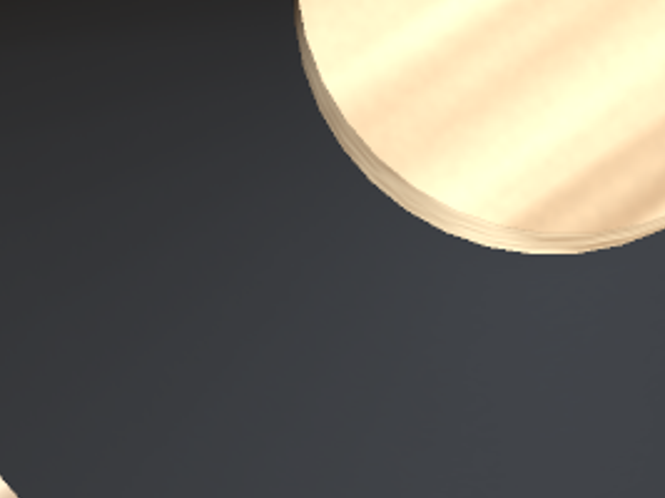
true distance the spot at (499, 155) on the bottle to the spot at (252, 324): 5 centimetres
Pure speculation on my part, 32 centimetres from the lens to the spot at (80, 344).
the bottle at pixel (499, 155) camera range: 28 centimetres
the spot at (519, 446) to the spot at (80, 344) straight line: 3 centimetres
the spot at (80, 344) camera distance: 34 centimetres
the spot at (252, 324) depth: 32 centimetres
